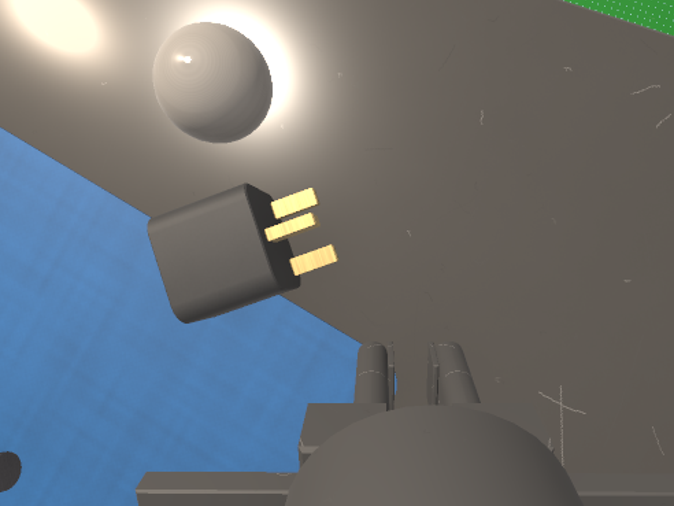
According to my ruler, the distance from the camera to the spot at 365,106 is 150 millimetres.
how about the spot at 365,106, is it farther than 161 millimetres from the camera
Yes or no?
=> no
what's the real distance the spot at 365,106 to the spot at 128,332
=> Straight line: 109 millimetres.
